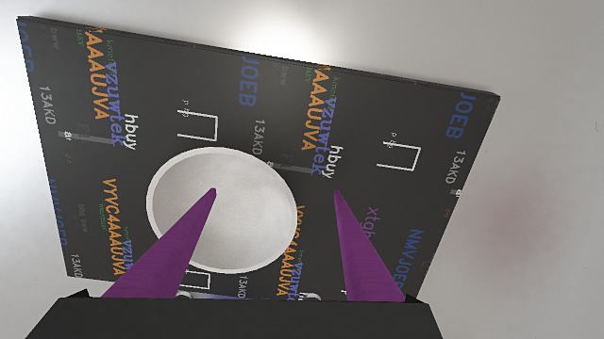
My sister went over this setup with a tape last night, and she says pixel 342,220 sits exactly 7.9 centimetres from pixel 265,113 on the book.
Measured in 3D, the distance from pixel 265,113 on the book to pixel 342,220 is 7.9 centimetres.
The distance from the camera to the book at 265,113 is 20 centimetres.
